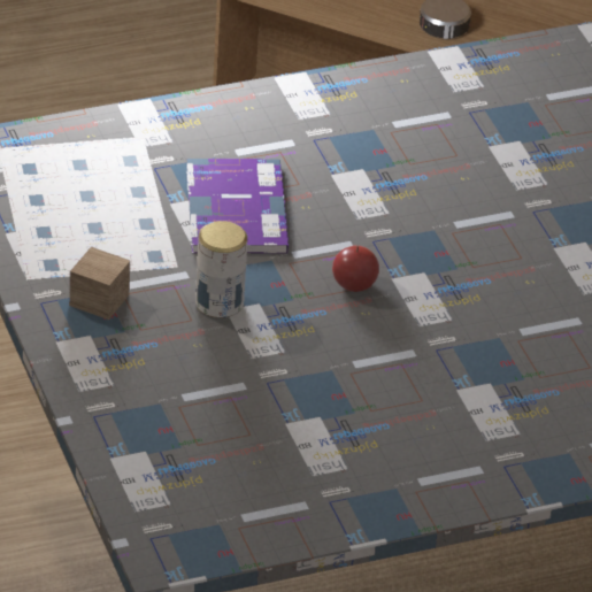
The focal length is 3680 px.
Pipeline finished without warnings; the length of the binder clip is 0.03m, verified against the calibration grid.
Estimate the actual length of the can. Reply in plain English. I'd put the can at 0.13m.
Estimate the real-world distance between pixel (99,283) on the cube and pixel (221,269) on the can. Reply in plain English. I'd say 0.17m.
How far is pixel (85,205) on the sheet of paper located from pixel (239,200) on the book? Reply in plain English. 0.22m
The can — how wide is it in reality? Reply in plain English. About 0.06m across.
